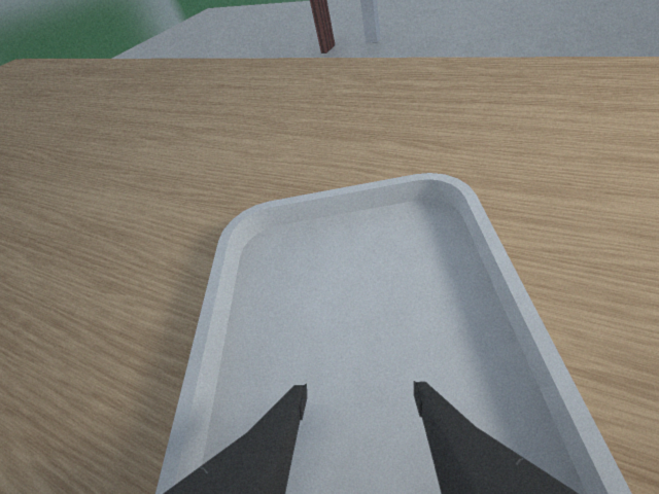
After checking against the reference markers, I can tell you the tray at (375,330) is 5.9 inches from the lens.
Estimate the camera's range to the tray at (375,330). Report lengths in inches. 5.9 inches.
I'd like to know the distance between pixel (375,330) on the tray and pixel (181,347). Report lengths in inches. About 3.7 inches.
